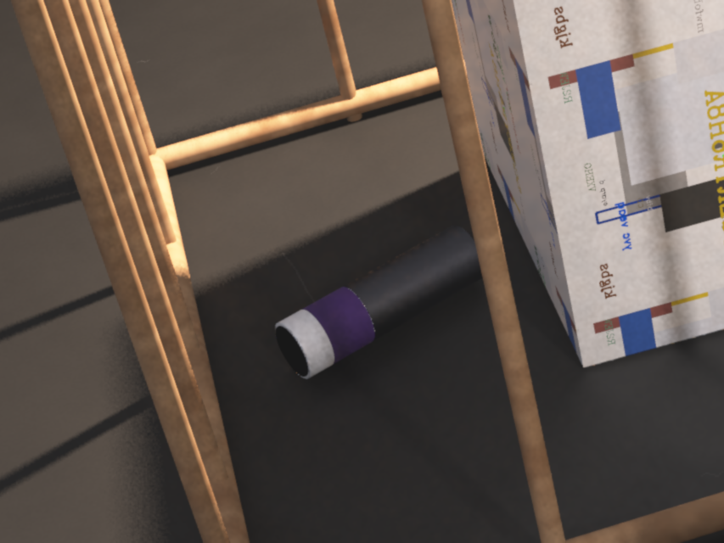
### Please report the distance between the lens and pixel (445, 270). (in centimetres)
About 41 cm

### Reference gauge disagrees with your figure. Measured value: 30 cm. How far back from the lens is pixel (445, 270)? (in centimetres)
30 cm

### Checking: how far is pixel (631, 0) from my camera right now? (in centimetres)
About 25 cm

